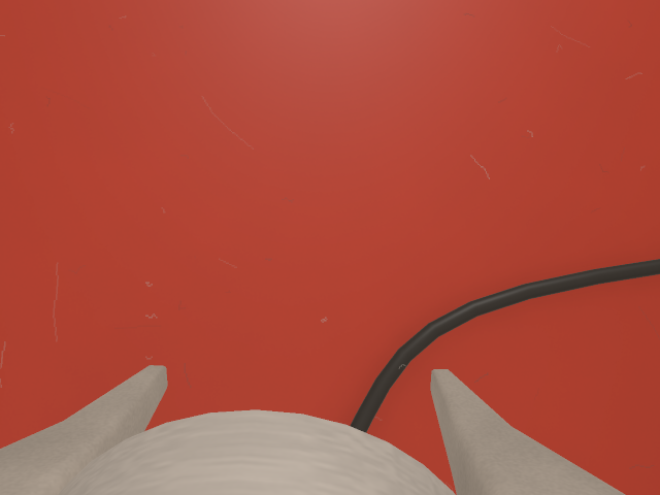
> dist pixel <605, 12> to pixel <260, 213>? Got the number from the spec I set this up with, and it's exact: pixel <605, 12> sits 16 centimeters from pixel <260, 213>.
16 centimeters
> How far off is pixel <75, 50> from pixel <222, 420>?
16.1 centimeters
